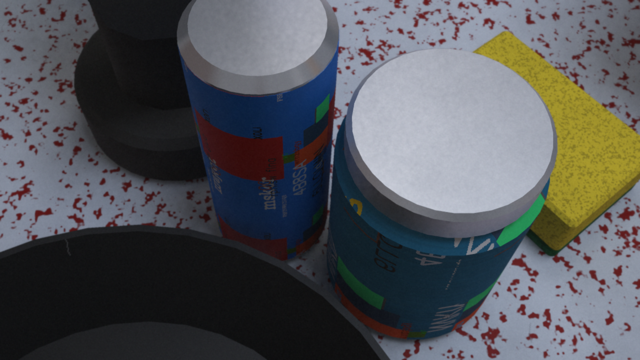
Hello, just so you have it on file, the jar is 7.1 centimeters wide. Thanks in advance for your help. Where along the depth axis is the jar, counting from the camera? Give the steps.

Actual span ≈ 7.1 cm, as given
Edges: (334, 155), (527, 231)
Apparent span = √((527 − 334)² + (231 − 155)²) = 207 px
Focal length ≈ 690 px
Distance from the camera = focal length × actual span / apparent span = 690 × 7.1 / 207 = 23.7 cm
